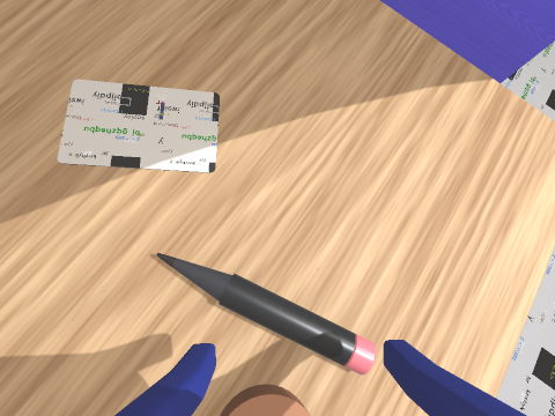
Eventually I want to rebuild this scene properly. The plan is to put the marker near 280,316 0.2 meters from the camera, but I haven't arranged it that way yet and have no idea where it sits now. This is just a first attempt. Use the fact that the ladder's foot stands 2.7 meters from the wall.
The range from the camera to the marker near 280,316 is 0.16 meters.
